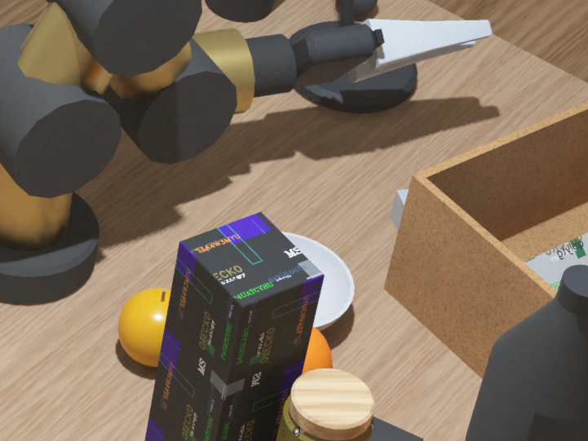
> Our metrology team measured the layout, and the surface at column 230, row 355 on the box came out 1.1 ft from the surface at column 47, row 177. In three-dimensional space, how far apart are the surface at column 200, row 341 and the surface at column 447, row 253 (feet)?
~1.3 ft
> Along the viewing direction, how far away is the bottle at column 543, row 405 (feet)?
~6.8 ft
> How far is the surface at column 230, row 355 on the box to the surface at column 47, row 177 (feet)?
1.1 ft
